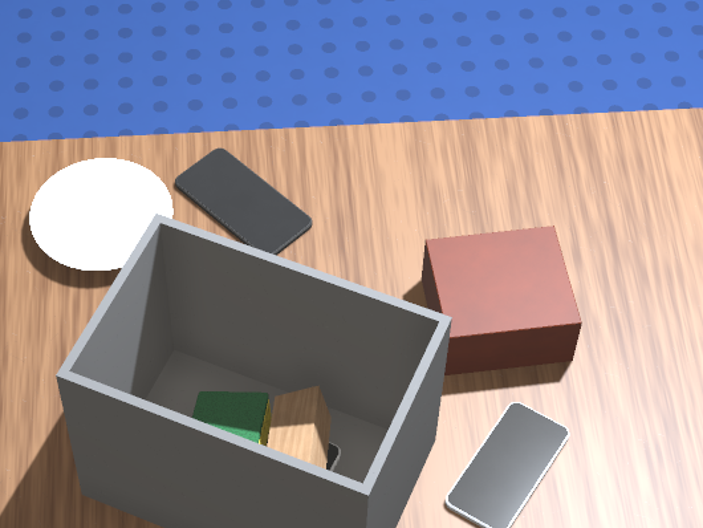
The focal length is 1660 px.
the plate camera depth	1.85 meters
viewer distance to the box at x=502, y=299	1.7 meters
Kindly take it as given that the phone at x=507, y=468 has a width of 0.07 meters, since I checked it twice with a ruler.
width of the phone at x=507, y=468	0.07 meters
